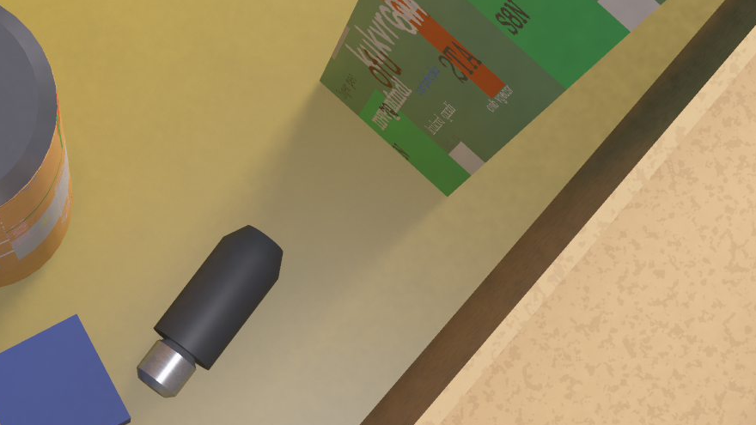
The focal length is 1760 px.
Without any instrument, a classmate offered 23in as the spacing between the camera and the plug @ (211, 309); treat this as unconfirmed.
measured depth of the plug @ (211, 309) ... 20in
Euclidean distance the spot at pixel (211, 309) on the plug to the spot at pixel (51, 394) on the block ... 2in
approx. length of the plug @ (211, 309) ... 2in
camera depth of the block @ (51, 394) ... 19in
